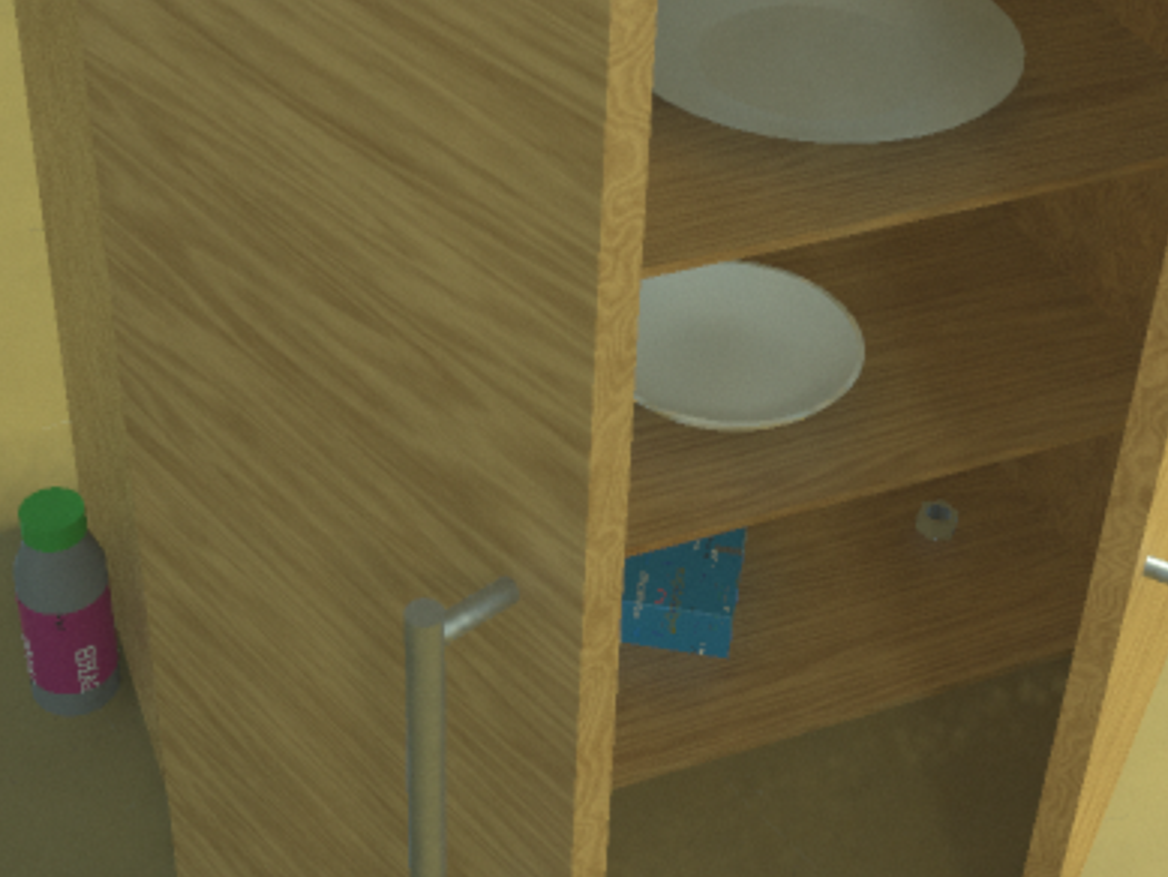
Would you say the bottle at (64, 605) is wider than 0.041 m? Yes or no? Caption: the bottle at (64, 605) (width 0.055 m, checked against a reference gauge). Yes
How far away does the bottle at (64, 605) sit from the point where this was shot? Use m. 1.299
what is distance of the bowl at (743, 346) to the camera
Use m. 1.344
